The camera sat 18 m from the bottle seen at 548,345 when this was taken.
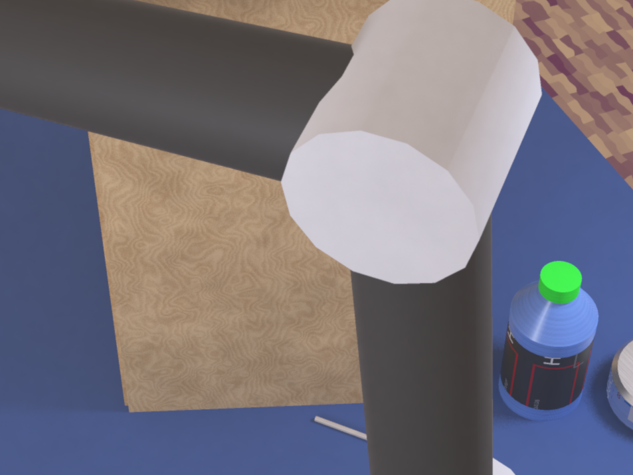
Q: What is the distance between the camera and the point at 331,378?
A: 1.222 m.
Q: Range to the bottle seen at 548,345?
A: 18 m can't be right. It looks like about 1.169 m.
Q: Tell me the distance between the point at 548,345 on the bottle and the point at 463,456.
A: 0.314 m.
